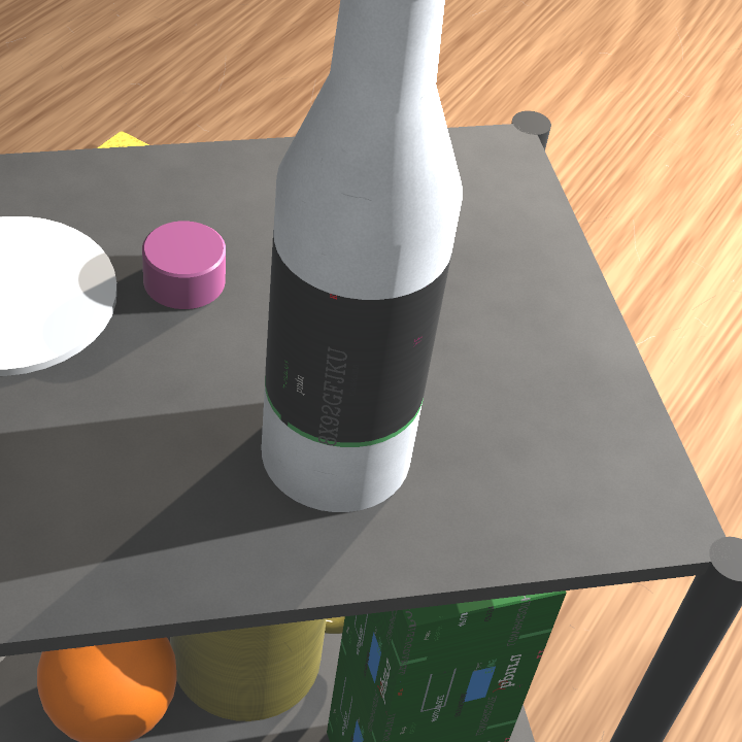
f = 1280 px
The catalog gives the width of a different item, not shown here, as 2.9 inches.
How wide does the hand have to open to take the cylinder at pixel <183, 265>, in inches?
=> 1.4
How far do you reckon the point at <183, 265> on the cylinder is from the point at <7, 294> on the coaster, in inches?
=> 3.1
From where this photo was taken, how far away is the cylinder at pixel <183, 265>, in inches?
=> 21.7
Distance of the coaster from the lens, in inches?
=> 21.9
